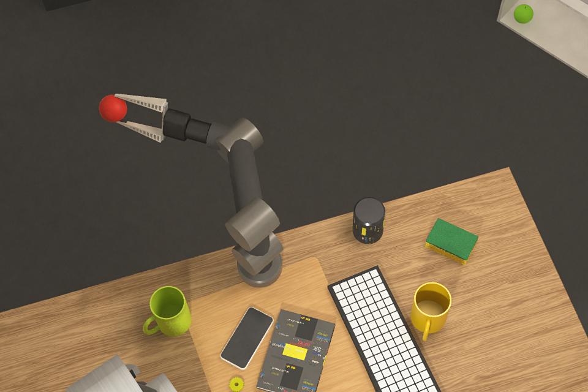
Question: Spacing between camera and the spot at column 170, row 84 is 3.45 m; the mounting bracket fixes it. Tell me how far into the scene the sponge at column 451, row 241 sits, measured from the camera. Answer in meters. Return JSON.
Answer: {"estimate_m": 2.33}

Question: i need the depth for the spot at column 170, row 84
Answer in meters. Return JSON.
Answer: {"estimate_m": 3.45}

